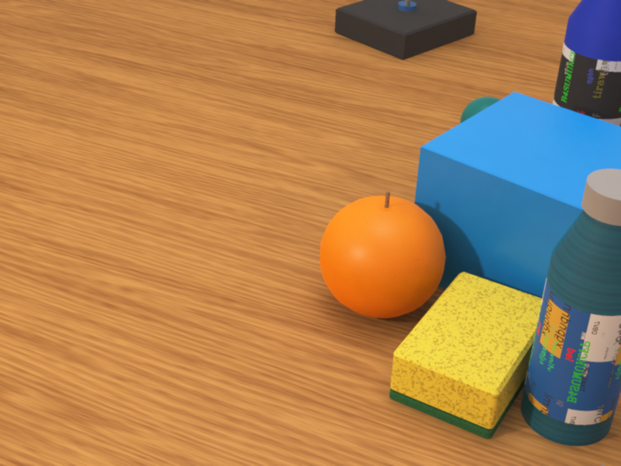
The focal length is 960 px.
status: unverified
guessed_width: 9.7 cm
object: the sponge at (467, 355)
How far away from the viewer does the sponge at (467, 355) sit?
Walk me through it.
Real span: about 6.5 cm
Opposite edges: (414, 327), (526, 374)
Span in pixels = sqrt((526 - 414)^2 + (374 - 327)^2) = 121 px
Distance from the camera = focal length * real span / span in pixels = 960 * 6.5 / 121 = 51.6 cm
